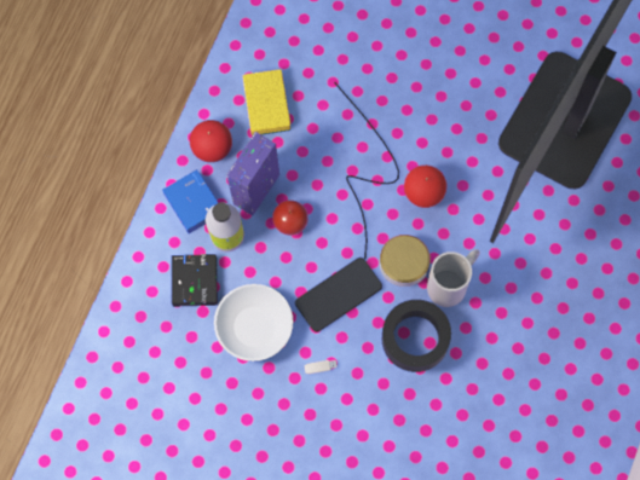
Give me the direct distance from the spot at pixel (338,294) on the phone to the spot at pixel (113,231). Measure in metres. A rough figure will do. 0.9
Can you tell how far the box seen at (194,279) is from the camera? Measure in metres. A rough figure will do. 2.4
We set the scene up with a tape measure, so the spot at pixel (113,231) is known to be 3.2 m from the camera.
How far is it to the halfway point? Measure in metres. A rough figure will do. 1.6
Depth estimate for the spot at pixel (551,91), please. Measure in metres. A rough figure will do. 2.5
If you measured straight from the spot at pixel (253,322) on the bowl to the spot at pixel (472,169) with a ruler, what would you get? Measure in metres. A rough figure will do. 0.5
